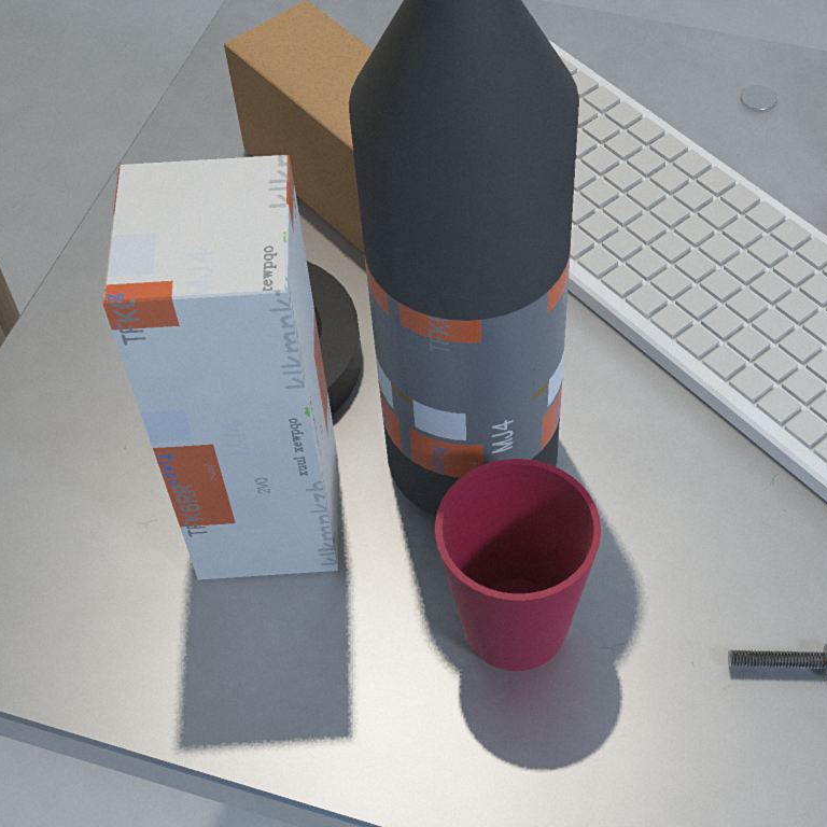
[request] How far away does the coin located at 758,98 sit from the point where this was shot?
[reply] 870 mm
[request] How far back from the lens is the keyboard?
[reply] 742 mm
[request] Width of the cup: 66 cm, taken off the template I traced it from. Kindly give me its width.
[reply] I think there's been a mix-up: it looks like 66 mm, not 66 cm.
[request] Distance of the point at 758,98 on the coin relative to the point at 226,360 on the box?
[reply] 464 mm
